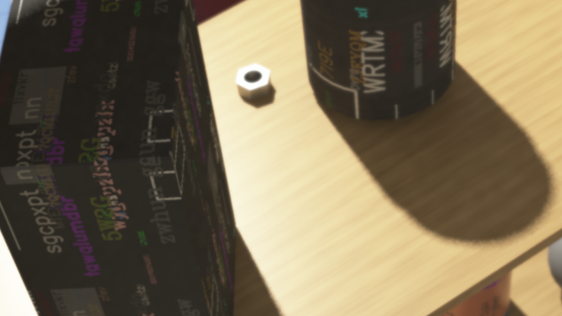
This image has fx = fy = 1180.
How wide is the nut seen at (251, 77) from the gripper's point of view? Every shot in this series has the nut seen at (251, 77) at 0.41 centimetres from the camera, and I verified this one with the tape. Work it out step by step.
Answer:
0.41 centimetres can't be right, so I'll go by the picture.
Depth ≈ 61.0 cm
Endpoints: (237, 85), (269, 79)
Size in the image = √((269 − 237)² + (85 − 79)²) = 33 px
True size = depth × size in the image / focal length = 61.0 × 33 / 1180 = 1.7 cm
